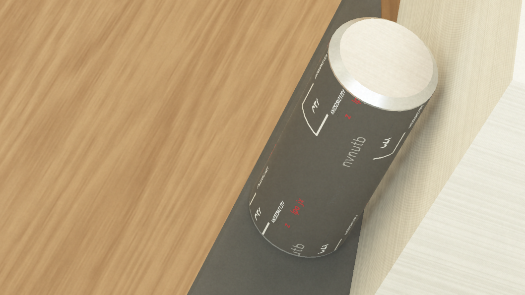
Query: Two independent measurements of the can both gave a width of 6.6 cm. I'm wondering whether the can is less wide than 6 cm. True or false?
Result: false
